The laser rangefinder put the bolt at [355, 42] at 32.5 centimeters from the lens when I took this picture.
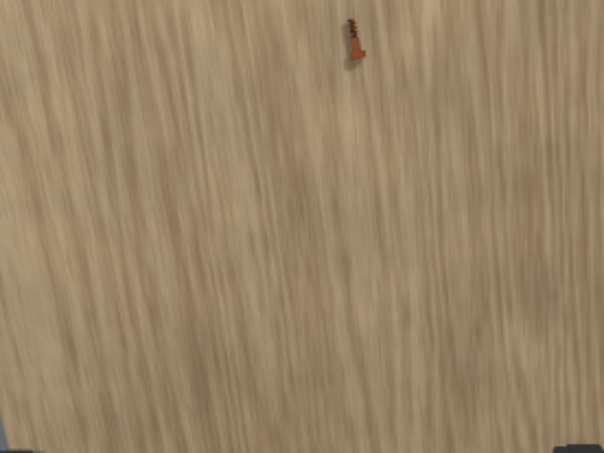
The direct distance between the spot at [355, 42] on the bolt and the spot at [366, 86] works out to 2.2 centimeters.
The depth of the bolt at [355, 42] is 32.5 centimeters.
